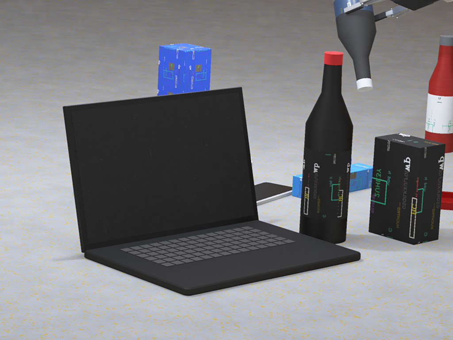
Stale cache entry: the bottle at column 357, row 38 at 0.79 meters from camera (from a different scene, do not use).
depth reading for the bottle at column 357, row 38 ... 3.47 meters
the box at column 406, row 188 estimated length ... 0.17 meters
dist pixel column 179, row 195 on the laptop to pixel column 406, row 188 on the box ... 0.36 meters
